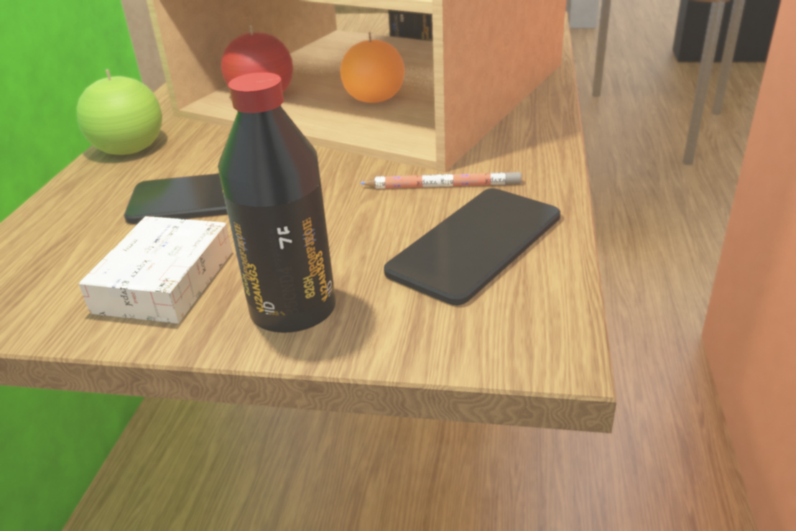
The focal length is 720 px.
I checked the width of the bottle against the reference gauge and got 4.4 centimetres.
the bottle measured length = 12.5 centimetres
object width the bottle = 4.4 centimetres
